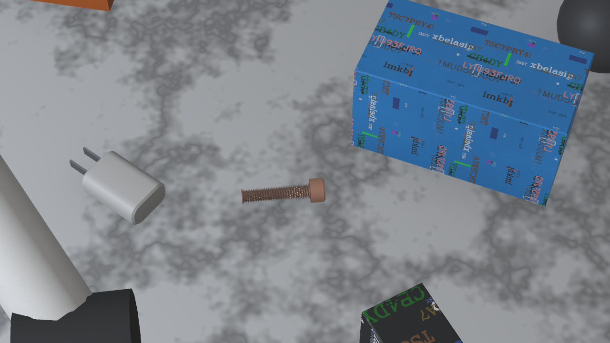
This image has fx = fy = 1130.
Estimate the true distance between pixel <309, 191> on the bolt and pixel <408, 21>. 125 millimetres
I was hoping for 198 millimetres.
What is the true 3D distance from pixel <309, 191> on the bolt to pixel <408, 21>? 125 millimetres
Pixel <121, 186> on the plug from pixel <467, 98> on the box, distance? 223 millimetres
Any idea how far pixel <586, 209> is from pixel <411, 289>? 188 millimetres
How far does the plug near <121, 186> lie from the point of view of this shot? 715 millimetres
